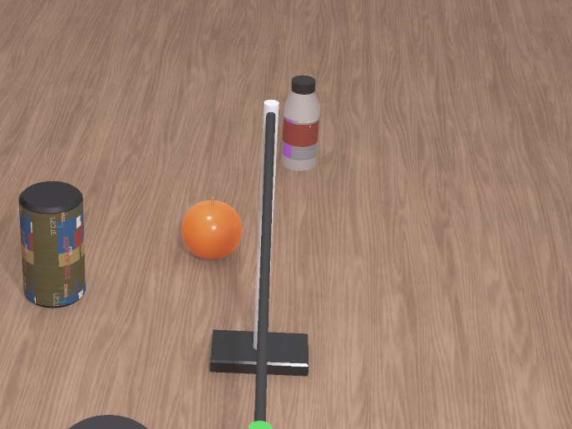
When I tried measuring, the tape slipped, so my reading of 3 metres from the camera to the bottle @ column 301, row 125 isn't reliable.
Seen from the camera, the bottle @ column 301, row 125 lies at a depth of 1.72 metres.
